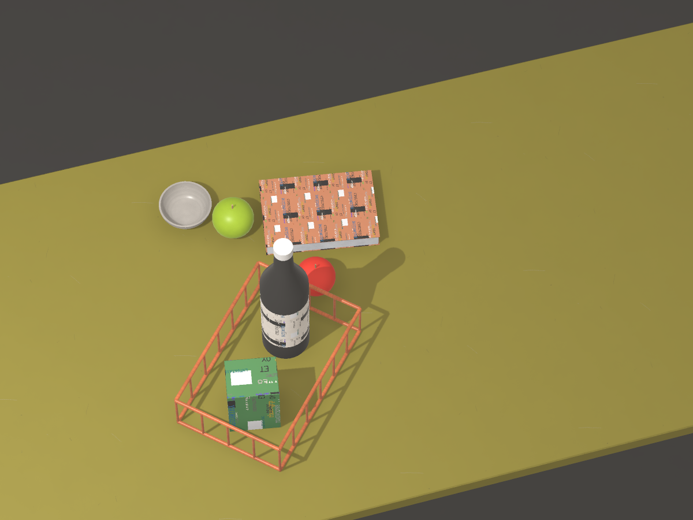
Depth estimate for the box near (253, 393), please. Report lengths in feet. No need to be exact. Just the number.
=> 13
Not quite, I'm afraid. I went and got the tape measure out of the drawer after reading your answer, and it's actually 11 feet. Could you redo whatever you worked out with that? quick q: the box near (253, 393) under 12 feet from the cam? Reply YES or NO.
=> YES
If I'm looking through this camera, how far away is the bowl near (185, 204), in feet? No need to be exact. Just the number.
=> 12
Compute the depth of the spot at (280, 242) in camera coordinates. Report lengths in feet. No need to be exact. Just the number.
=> 11
